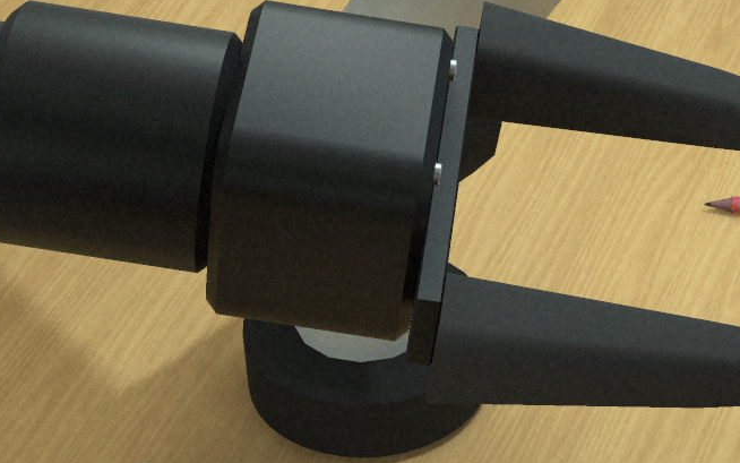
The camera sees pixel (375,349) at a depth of 870mm.
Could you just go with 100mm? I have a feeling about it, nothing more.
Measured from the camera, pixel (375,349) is 870mm away.
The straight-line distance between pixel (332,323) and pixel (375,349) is 350mm.
